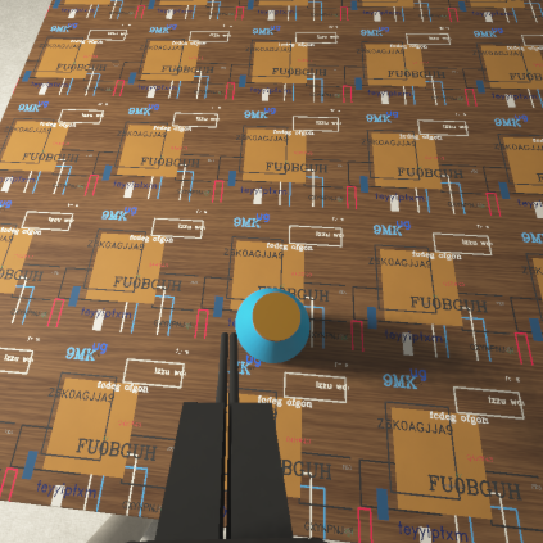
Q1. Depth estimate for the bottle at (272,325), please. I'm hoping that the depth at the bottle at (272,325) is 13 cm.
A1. That's 17.8 cm.

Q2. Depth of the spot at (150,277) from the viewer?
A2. 32.9 cm, roughly.

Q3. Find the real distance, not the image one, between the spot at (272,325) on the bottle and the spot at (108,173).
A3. Roughly 33.6 cm in a straight line.

